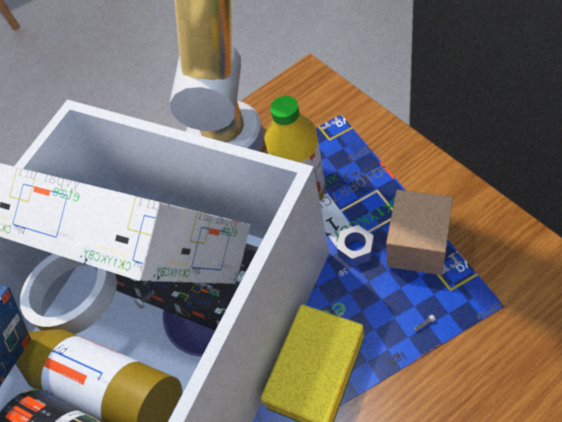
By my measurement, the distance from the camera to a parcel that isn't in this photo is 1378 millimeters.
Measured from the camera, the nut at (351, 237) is 701 millimeters away.
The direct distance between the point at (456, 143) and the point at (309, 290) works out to 615 millimeters.
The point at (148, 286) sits 630 millimeters from the camera.
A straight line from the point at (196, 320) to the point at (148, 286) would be 61 millimeters long.
